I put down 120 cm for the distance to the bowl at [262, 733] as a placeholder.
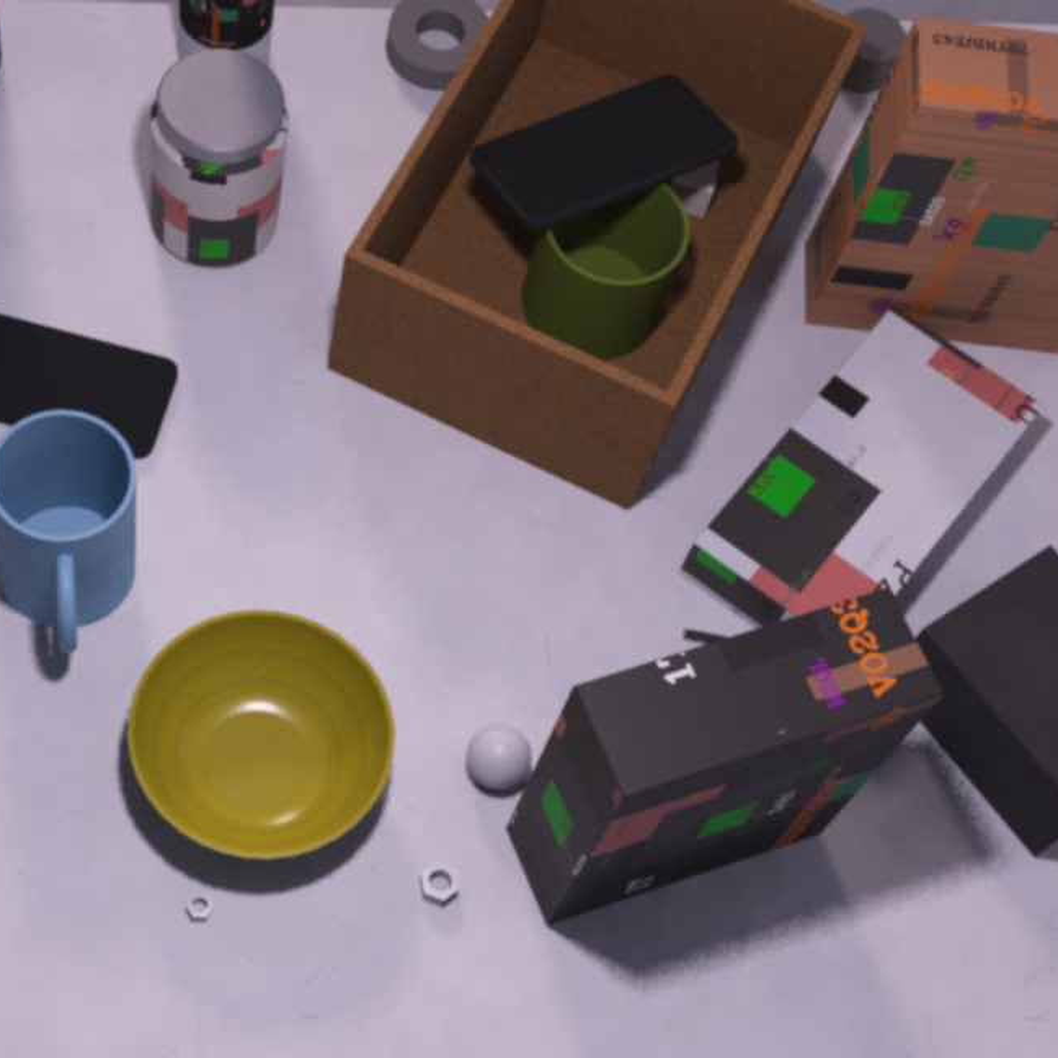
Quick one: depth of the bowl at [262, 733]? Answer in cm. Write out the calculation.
Physical size ≈ 14.3 cm
Edges: (128, 733), (394, 733)
Apparent size = 394 − 128 = 266 px
Focal length ≈ 2140 px
Distance from the camera = focal length × physical size ÷ apparent size = 2140 × 14.3 ÷ 266 = 115.0 cm
